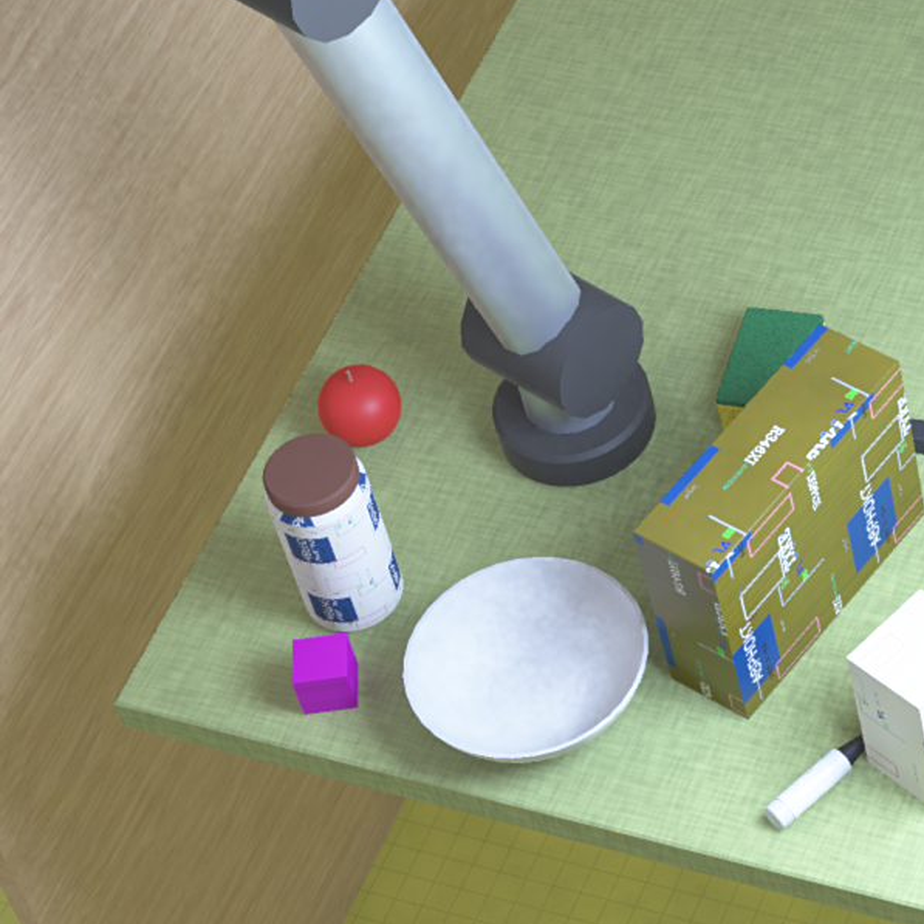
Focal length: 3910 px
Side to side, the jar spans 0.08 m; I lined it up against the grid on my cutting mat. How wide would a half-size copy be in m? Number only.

0.04

